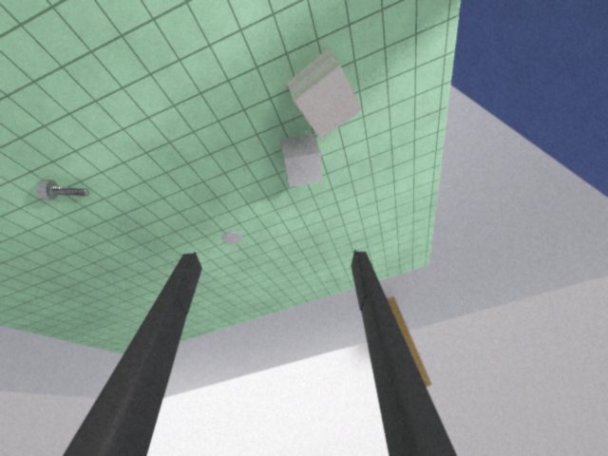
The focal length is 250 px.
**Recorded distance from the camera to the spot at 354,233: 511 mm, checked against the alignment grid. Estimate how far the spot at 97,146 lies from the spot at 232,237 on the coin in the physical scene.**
224 mm

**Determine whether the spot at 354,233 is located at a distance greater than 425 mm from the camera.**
Yes

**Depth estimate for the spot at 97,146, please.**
297 mm

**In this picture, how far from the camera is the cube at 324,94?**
245 mm

